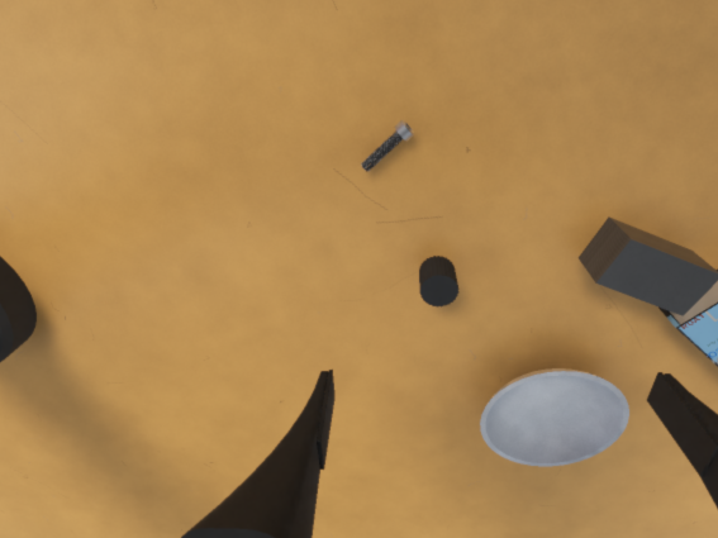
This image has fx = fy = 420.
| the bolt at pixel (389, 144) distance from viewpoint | 17.1 cm |
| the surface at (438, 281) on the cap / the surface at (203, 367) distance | 15.7 cm |
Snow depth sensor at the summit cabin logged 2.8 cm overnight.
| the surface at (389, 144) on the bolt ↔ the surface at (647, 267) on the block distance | 11.9 cm |
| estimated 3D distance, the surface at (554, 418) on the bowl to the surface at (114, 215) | 26.5 cm |
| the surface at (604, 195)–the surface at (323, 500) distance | 28.6 cm |
